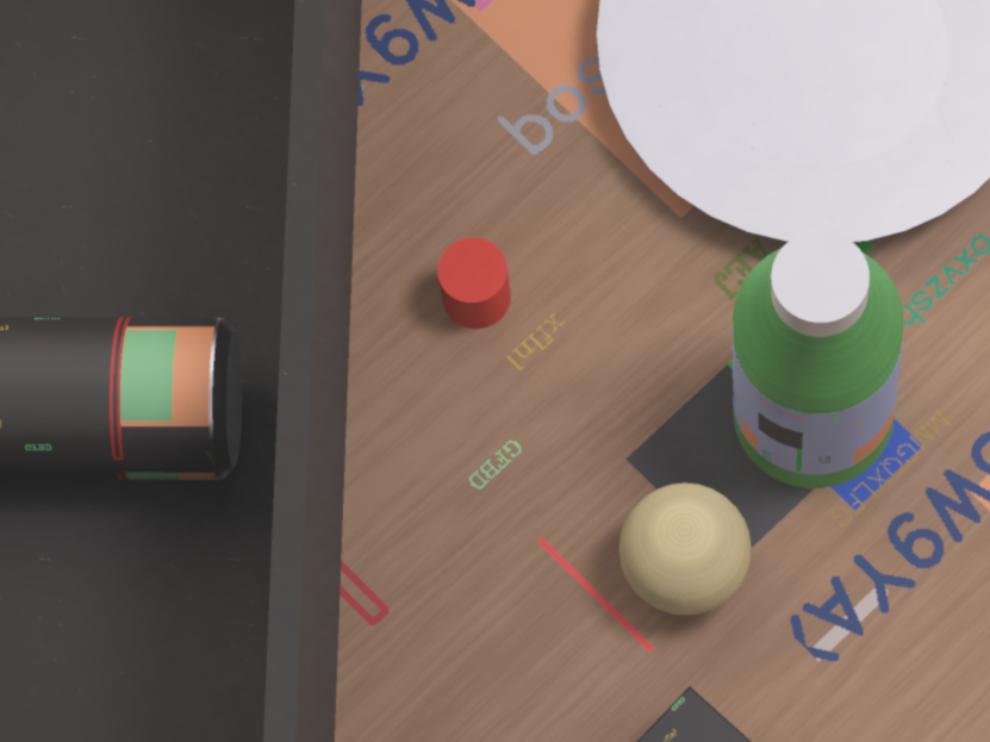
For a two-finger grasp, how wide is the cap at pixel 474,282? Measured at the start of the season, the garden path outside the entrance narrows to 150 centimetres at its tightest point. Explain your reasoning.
Distance from the camera: about 144.8 cm
Opposite edges: (441, 288), (508, 277)
Size in the image = sqrt((508 - 441)^2 + (288 - 277)^2) = 68 px
Focal length: about 4380 px
Physical size = distance from the camera * size in the image / focal length = 144.8 * 68 / 4380 = 2.2 cm
